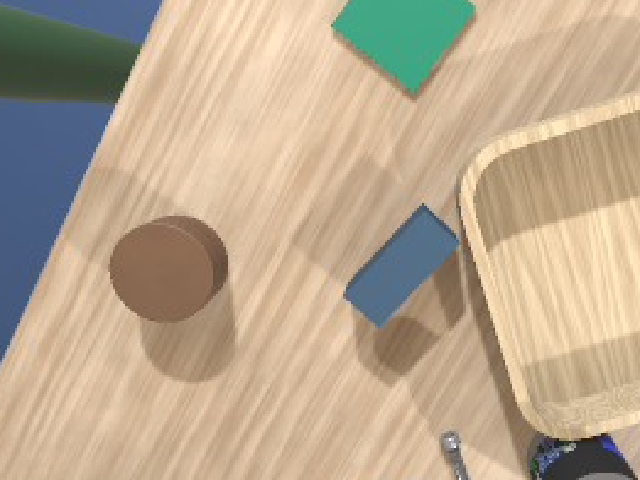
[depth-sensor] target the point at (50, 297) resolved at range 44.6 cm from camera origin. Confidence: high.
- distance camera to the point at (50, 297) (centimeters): 44.6
